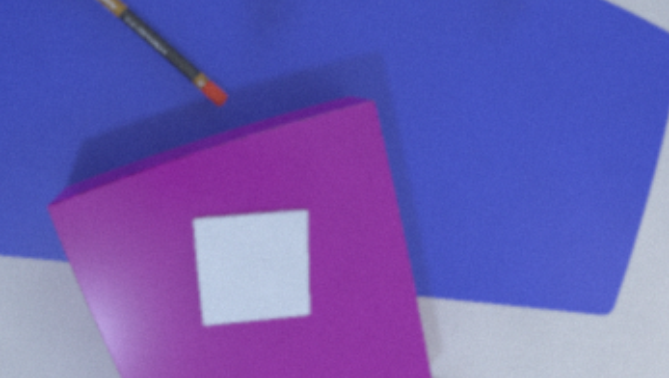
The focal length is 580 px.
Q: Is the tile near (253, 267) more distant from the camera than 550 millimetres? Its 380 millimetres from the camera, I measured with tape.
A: No
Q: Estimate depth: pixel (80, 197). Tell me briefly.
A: The camera is separated from pixel (80, 197) by 347 millimetres.
